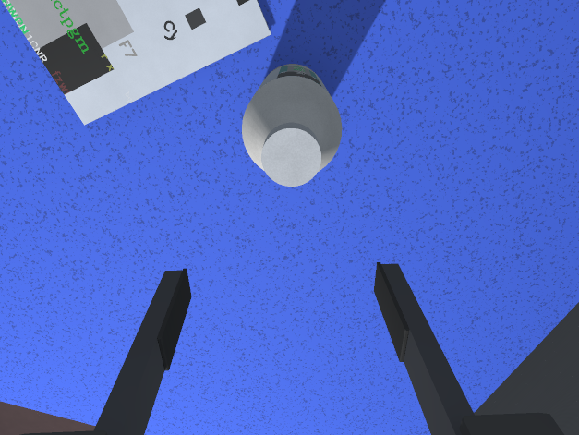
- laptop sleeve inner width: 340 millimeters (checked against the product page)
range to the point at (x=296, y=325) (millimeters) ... 475
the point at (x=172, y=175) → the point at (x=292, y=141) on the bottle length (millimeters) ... 239
